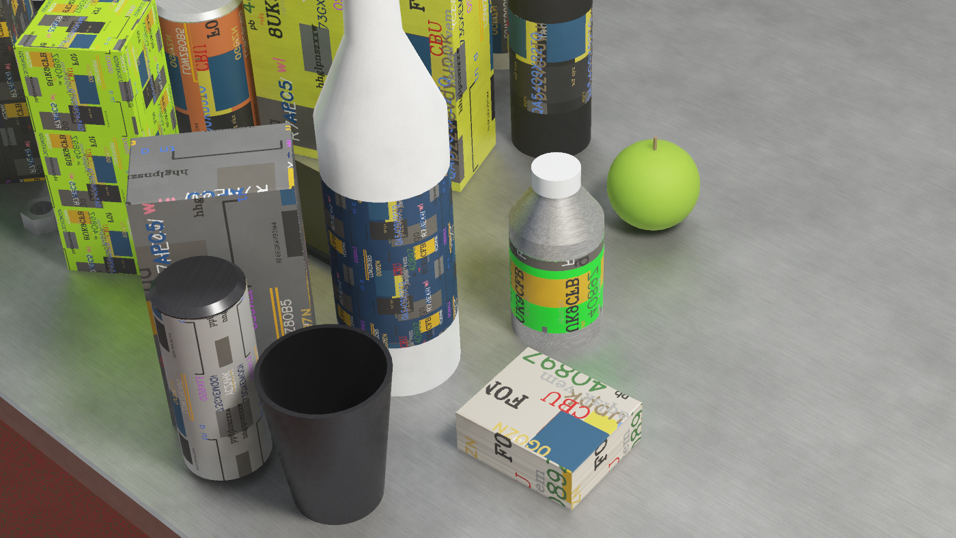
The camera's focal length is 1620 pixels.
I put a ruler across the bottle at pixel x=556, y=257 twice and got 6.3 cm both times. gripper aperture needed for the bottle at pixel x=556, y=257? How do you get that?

Actual size = 6.3 cm (as stated)
Answer: 6.3 cm
